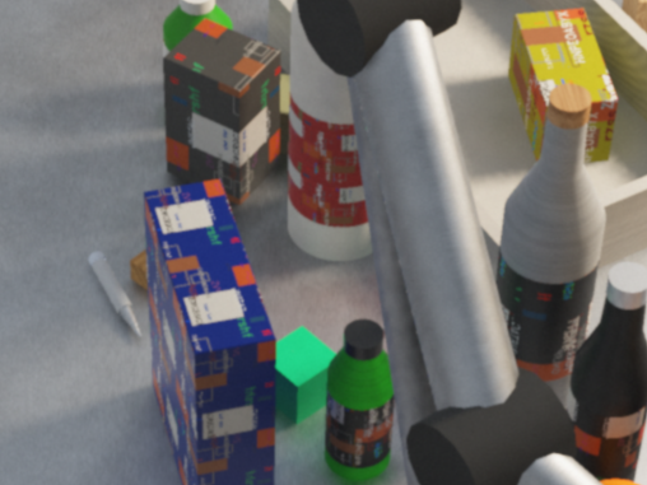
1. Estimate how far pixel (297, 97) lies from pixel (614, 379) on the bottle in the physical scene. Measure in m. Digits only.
0.37
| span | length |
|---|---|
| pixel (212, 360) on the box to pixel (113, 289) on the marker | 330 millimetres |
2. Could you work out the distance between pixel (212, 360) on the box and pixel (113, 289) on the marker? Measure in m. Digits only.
0.33
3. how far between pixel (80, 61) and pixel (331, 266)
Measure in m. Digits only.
0.35
